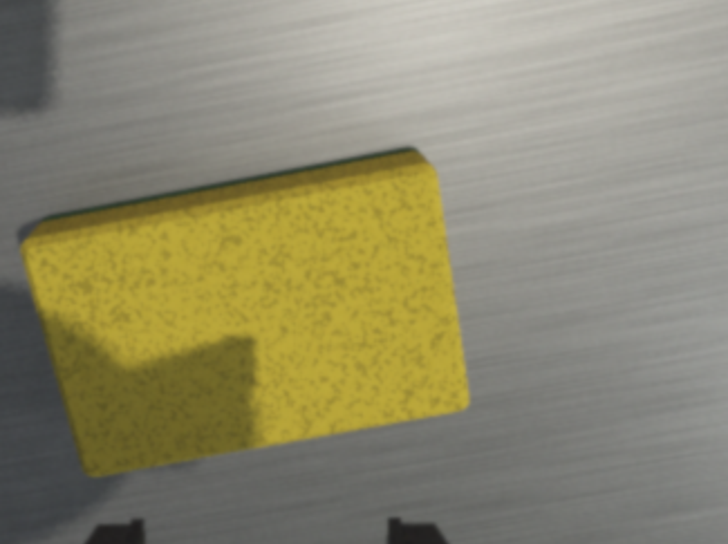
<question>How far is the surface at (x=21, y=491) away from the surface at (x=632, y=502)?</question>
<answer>19.1 cm</answer>
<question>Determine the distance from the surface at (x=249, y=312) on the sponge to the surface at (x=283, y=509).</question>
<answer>Around 8.1 cm.</answer>
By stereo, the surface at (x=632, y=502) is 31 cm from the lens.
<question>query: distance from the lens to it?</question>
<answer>31 cm.</answer>
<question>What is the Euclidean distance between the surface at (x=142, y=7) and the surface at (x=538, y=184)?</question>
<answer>It comes to 12.3 cm.</answer>
